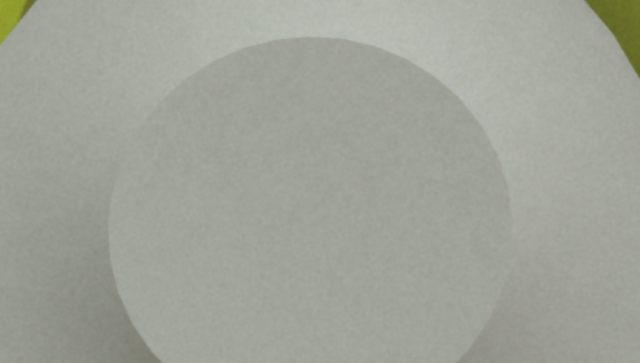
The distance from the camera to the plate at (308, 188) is 41.5 cm.
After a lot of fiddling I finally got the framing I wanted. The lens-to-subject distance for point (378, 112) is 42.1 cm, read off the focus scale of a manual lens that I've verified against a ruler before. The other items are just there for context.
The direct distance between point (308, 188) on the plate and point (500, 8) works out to 6.6 cm.
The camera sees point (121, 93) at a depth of 42 cm.
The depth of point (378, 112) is 42.1 cm.
